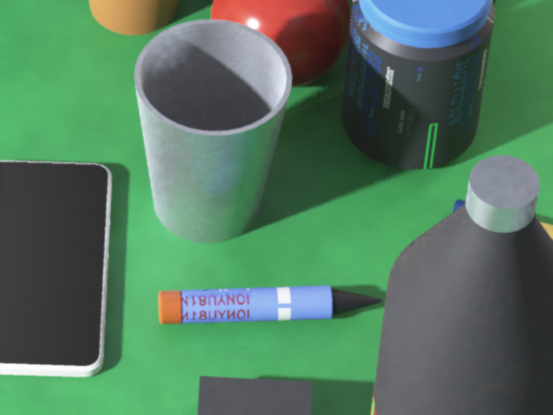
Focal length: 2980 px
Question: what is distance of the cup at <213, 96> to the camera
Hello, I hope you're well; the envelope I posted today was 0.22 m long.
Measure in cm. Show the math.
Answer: Actual size ~ 7.6 cm
Edges: (144, 141), (282, 119)
Size in pixels = sqrt((282 - 144)**2 + (141 - 119)**2) = 140 px
Distance from the camera = focal length * actual size / size in pixels = 2980 * 7.6 / 140 = 161.8 cm
